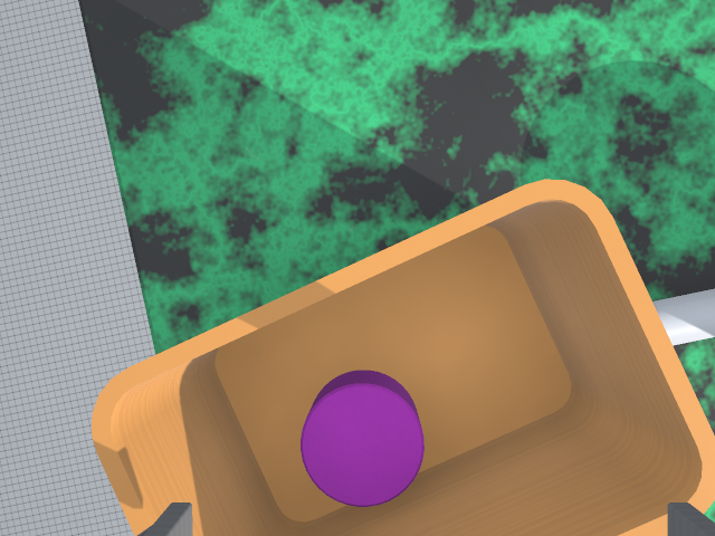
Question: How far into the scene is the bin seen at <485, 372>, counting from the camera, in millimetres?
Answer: approx. 214 mm

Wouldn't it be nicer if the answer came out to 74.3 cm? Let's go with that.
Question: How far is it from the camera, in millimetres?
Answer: approx. 214 mm

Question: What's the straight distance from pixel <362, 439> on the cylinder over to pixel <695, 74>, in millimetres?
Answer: approx. 173 mm

